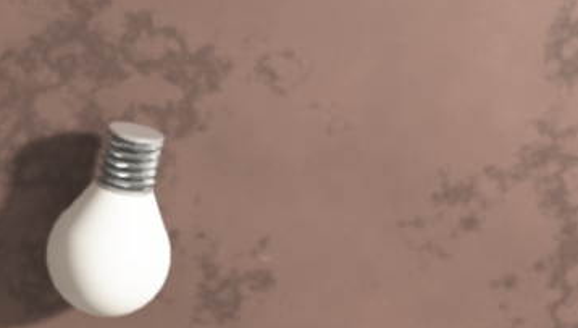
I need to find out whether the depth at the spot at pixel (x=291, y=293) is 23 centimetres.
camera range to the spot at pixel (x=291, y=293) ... 26 centimetres
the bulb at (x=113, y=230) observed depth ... 22 centimetres
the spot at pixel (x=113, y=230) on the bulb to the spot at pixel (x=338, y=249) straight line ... 6 centimetres
